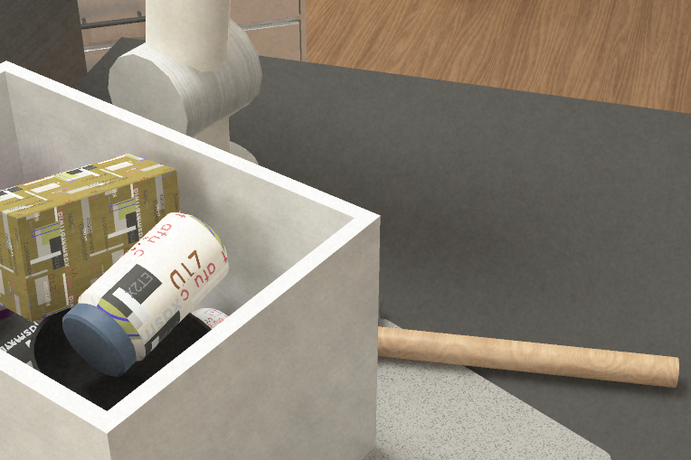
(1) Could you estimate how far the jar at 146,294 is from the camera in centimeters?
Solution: Along the camera's viewing axis, the jar at 146,294 is 82.7 cm out.
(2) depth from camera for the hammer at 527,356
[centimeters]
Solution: The range from the camera to the hammer at 527,356 is 103.6 cm.
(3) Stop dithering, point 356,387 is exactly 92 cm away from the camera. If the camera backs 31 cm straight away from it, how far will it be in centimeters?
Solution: It works out to 123 cm.
